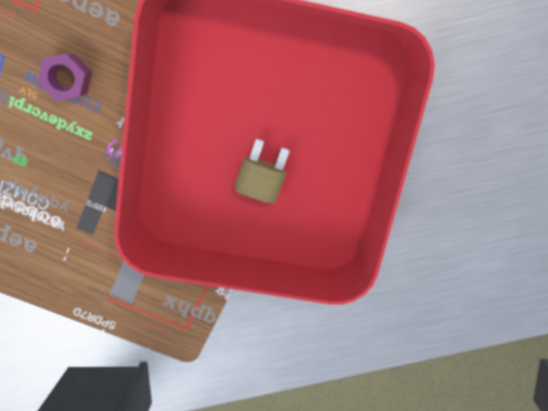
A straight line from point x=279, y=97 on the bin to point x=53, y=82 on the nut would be 7 in long.
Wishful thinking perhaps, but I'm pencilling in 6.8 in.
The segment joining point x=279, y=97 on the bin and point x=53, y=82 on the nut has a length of 7 in.
